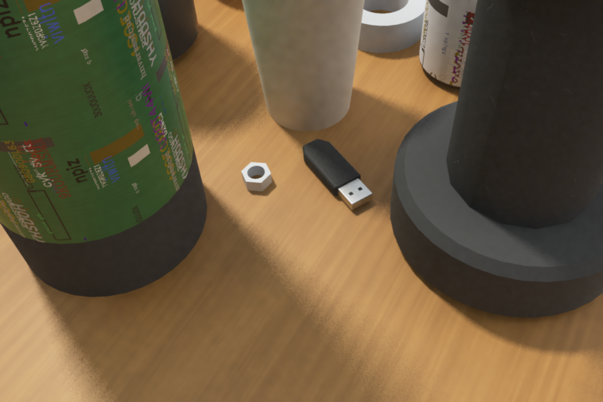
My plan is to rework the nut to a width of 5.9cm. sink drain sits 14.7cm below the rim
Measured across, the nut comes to 1.4cm.
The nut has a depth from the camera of 31.6cm.
